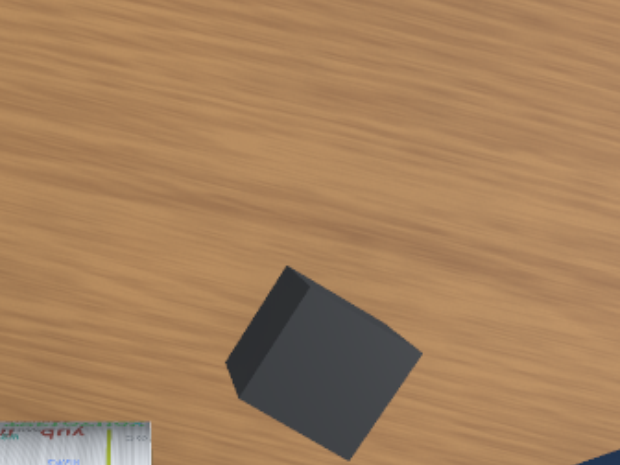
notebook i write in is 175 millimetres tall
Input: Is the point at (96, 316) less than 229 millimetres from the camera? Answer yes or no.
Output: Yes.
